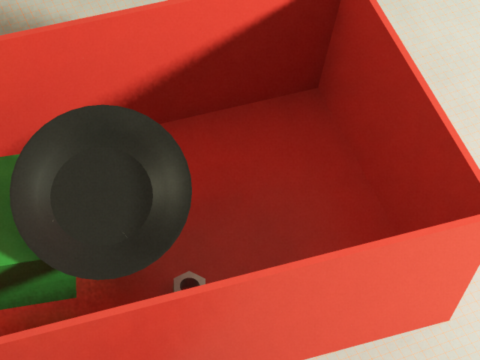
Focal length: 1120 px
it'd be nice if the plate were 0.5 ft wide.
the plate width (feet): 0.7
